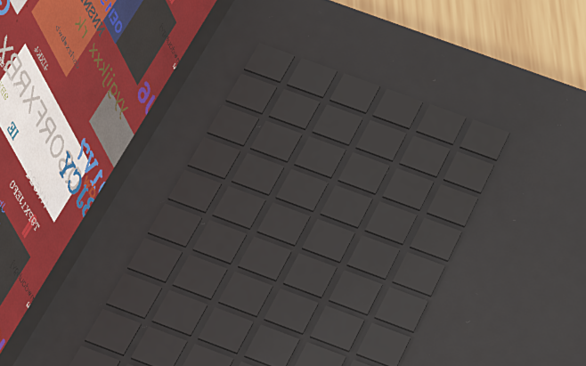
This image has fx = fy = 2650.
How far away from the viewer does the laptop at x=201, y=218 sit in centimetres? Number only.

103.7

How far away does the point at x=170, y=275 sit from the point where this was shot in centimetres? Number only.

101.9

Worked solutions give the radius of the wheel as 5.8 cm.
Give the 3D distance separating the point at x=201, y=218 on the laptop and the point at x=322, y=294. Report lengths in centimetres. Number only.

5.9

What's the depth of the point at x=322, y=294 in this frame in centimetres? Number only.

101.7

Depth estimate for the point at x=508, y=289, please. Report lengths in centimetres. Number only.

102.6

